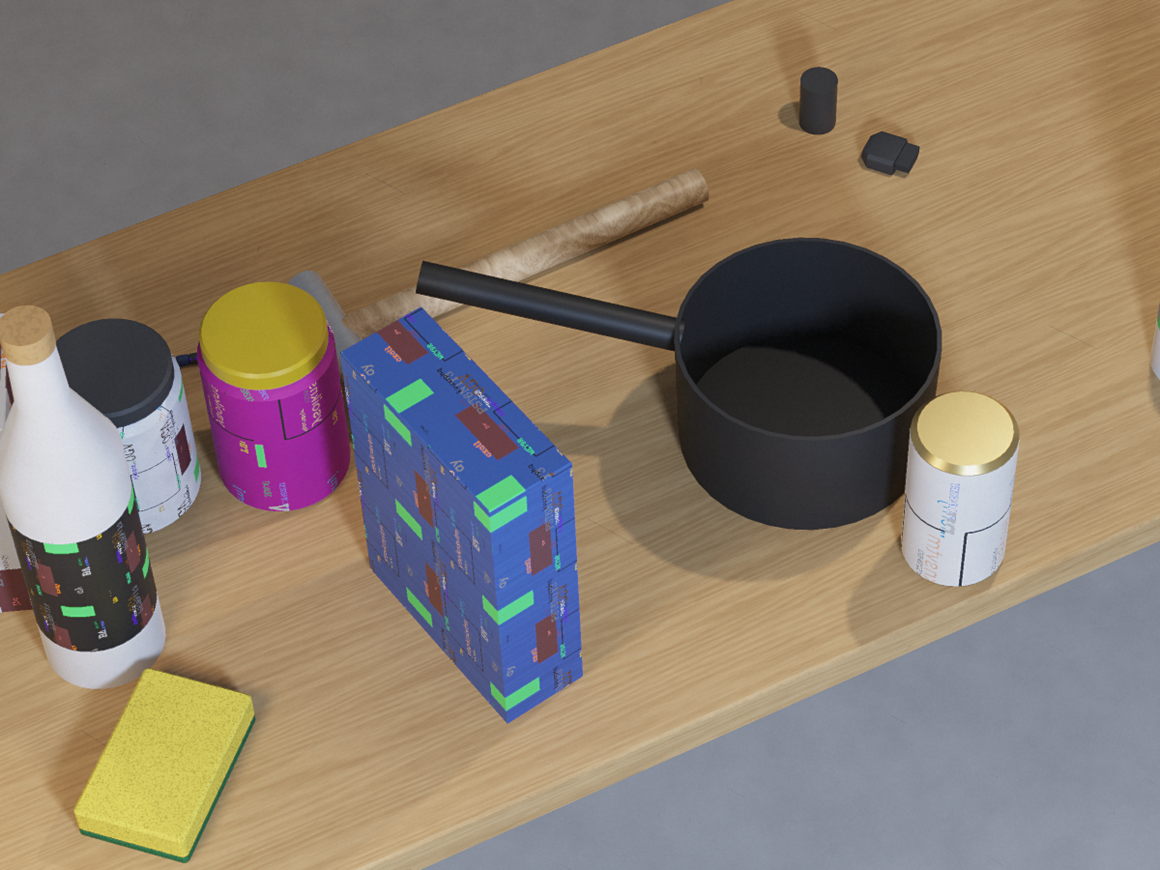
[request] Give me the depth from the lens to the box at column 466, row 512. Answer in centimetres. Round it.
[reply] 175 centimeters
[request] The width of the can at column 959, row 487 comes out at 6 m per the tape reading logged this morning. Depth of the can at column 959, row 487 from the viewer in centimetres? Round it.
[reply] 186 centimeters
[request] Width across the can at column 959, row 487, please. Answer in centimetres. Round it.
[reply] Roughly 6 centimeters. The 6 m figure must have the wrong number or unit.
